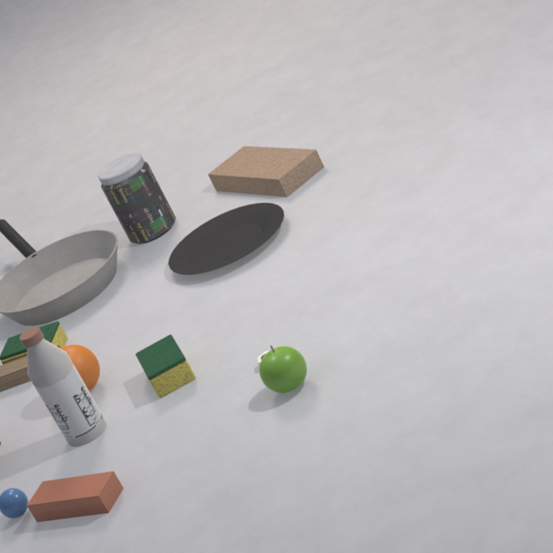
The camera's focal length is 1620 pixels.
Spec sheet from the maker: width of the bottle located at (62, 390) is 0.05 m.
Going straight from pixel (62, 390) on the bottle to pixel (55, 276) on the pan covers 0.52 m.
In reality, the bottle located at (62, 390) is 0.05 m wide.
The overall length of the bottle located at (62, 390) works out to 0.15 m.
